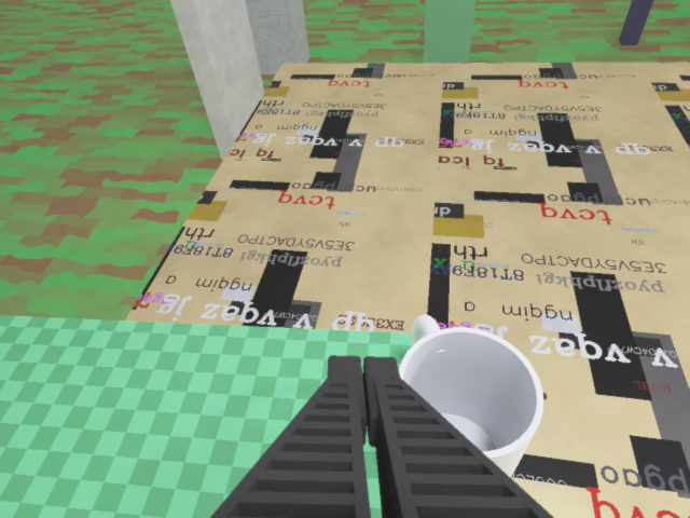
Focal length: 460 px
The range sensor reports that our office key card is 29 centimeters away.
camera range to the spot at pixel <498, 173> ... 53 centimeters
